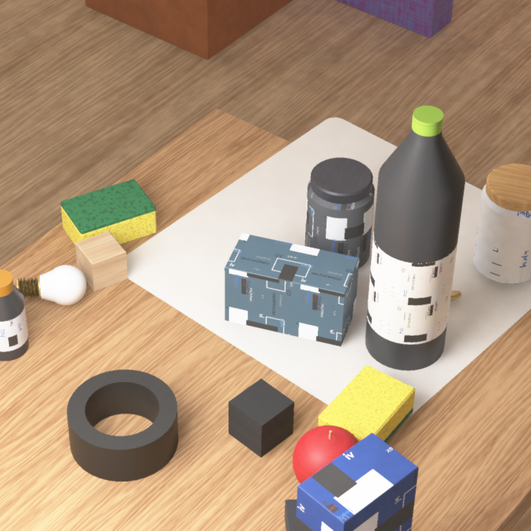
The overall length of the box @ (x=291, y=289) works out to 15 cm.
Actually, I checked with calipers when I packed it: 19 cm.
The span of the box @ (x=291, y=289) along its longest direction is 19 cm.
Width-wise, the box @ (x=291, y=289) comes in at 13 cm.
